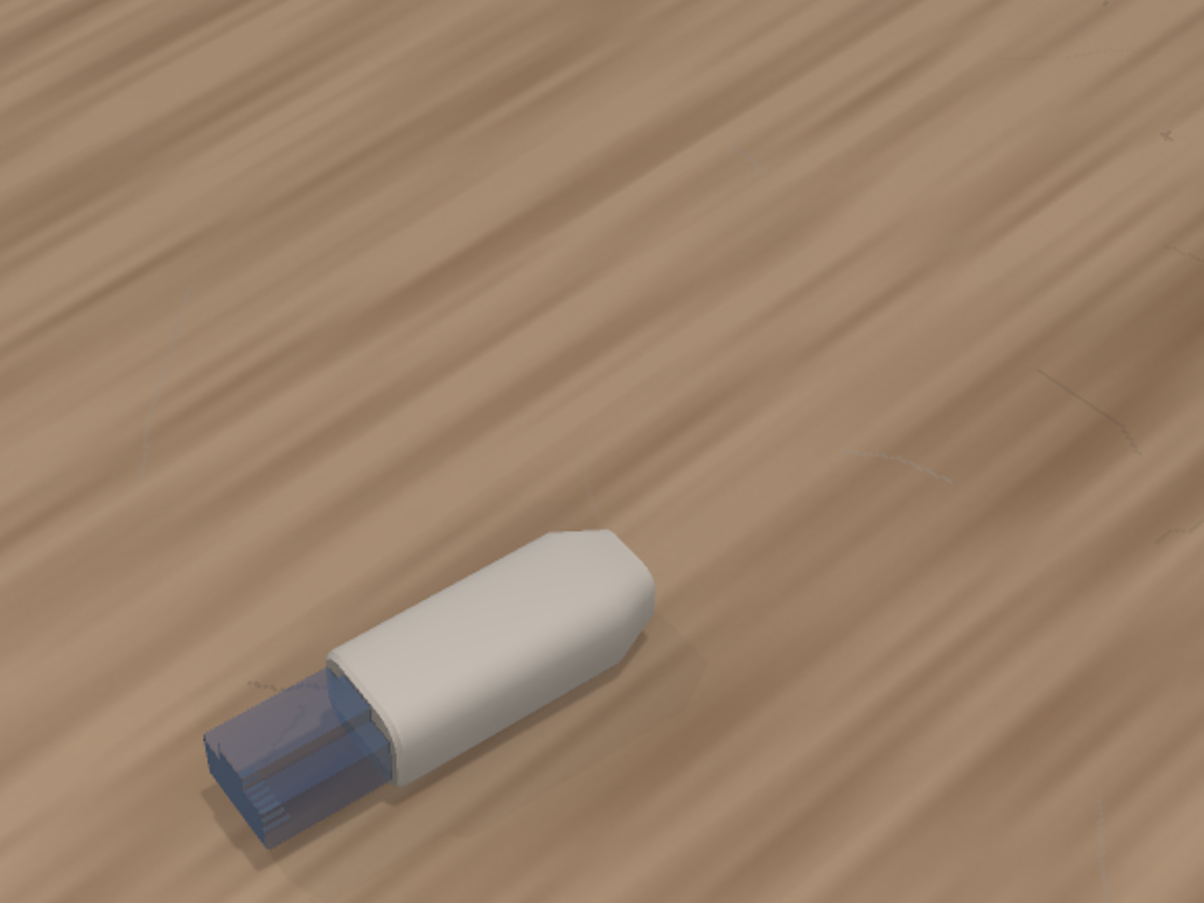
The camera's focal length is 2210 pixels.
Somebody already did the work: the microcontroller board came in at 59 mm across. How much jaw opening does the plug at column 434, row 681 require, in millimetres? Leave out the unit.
15
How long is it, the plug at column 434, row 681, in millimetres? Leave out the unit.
50
